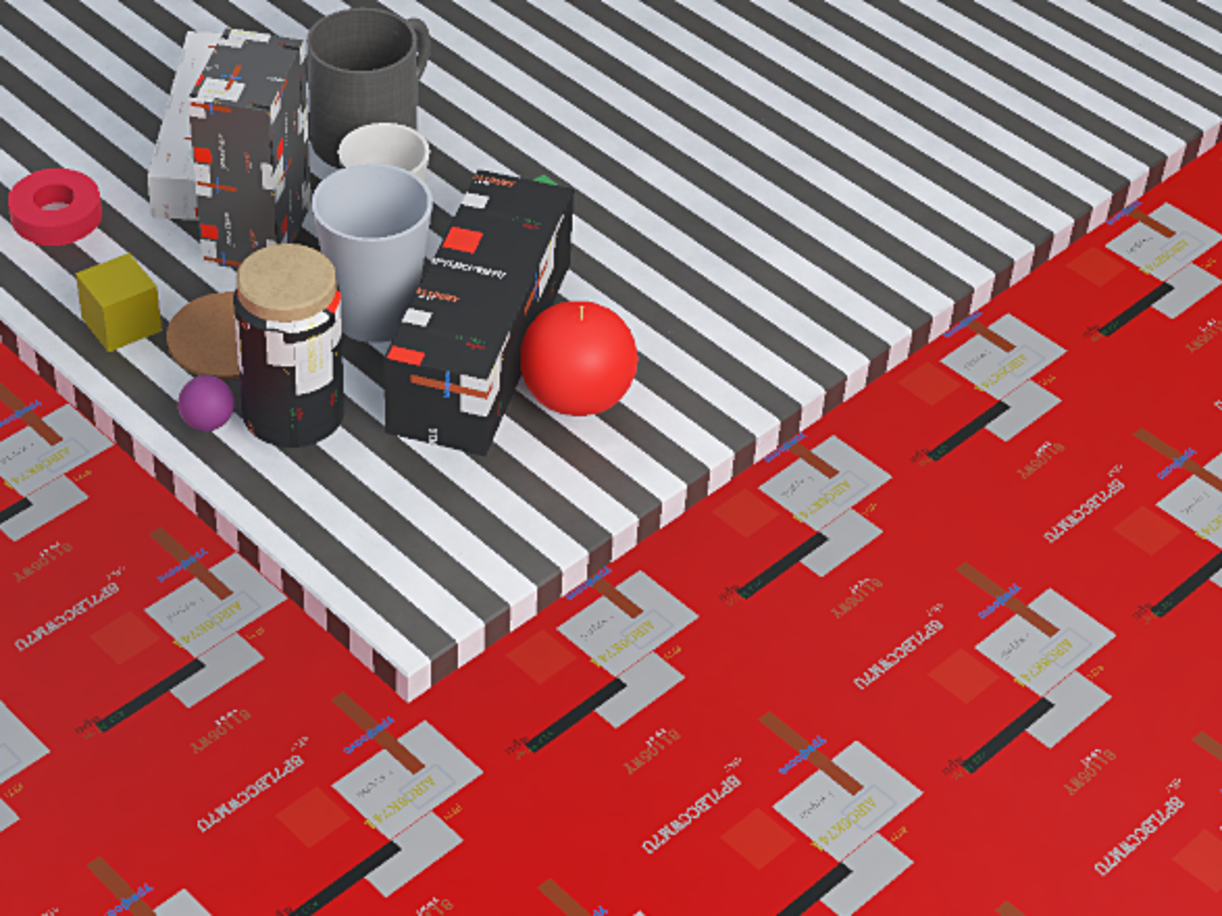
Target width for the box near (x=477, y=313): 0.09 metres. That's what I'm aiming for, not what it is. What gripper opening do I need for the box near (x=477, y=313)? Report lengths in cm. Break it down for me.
Depth: about 173.3 cm
Opposite edges: (420, 284), (525, 330)
Apparent size = sqrt((525 - 420)^2 + (330 - 284)^2) = 115 px
Focal length: about 2460 px
True size = depth * apparent size / focal length = 173.3 * 115 / 2460 = 8.1 cm
